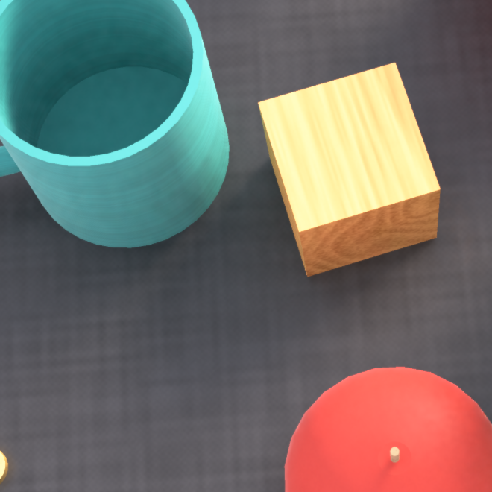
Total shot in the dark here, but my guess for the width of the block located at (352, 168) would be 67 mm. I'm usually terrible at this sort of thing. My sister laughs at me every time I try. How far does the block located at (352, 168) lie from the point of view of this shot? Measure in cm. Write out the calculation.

True span ≈ 4.8 cm
Opposite edges: (280, 190), (424, 146)
Apparent span = √((424 - 280)² + (190 - 146)²) = 151 px
Focal length ≈ 1480 px
Distance = focal length × true span / apparent span = 1480 × 4.8 / 151 = 47.0 cm
